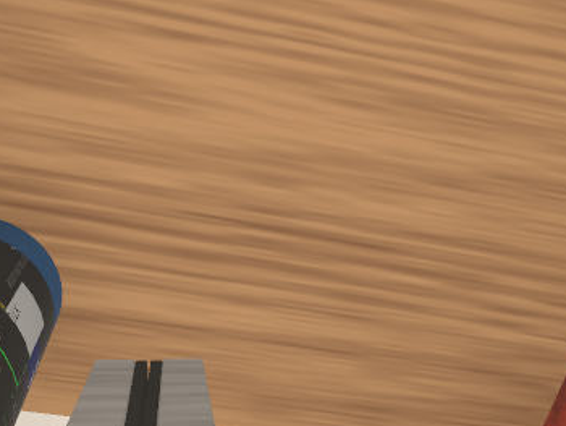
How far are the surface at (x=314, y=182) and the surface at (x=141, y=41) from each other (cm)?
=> Around 7.9 cm.
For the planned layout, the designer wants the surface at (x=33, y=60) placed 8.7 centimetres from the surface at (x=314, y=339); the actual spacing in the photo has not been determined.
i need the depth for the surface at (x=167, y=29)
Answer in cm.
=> Around 18.2 cm.
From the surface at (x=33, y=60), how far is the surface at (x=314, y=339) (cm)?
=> Around 15.1 cm.
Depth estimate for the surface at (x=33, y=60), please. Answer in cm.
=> Around 17.7 cm.
